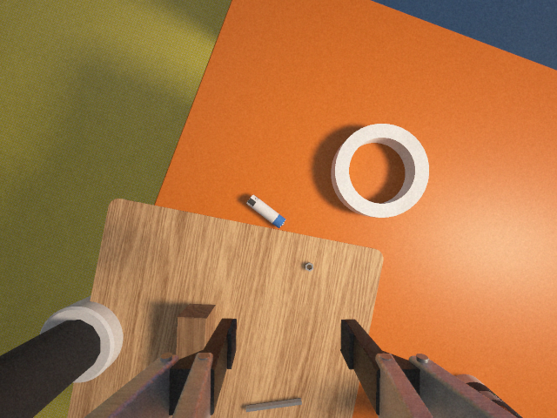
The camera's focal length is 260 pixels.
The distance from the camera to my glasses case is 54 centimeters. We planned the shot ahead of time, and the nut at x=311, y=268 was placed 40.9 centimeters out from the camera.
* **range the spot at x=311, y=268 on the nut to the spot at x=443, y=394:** 28.9 centimeters
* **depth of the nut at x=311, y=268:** 40.9 centimeters
